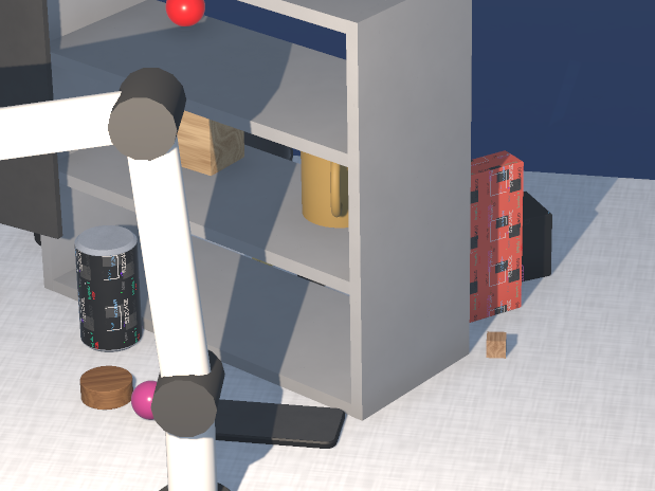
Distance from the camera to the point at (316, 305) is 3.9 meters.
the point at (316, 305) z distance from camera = 3.9 meters
